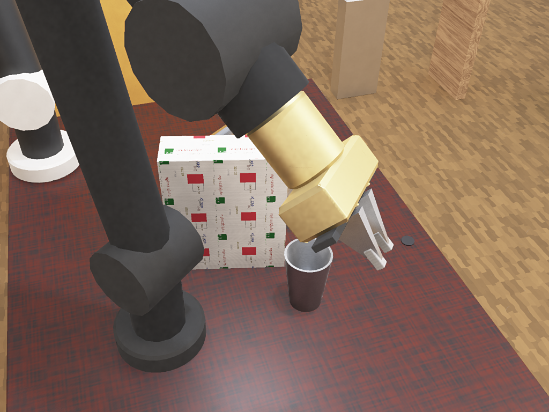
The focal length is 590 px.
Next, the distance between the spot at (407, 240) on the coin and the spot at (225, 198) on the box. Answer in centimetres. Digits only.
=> 32.5
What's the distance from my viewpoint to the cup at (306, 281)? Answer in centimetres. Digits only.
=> 79.6
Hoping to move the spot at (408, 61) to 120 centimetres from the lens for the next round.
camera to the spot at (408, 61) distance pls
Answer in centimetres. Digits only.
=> 301.6
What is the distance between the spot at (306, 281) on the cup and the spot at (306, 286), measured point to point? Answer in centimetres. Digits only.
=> 1.1
